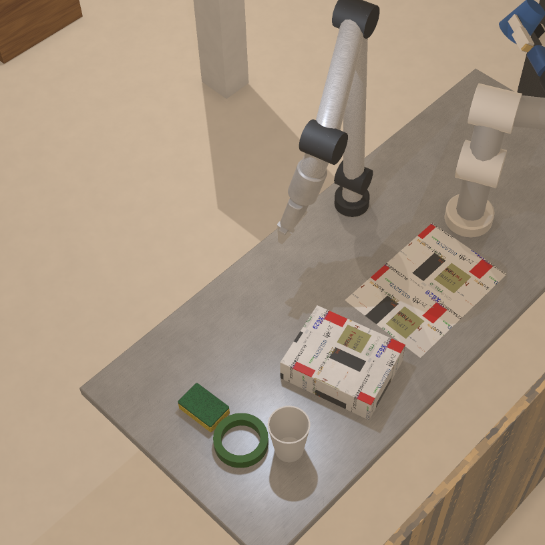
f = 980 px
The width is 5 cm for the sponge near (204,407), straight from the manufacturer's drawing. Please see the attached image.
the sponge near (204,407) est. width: 5 cm
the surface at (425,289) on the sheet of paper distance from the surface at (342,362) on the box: 24 cm
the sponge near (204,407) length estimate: 7 cm
